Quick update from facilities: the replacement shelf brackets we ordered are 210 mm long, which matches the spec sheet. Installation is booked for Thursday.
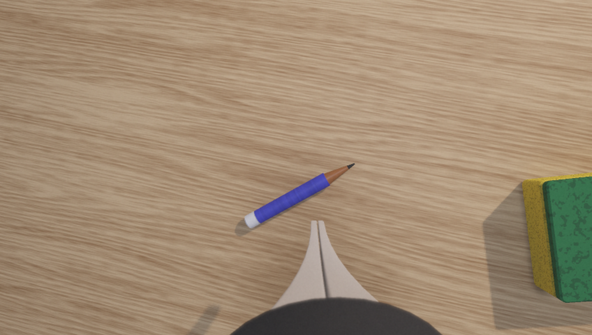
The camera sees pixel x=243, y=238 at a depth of 260 mm.
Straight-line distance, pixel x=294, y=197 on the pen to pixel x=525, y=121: 166 mm.
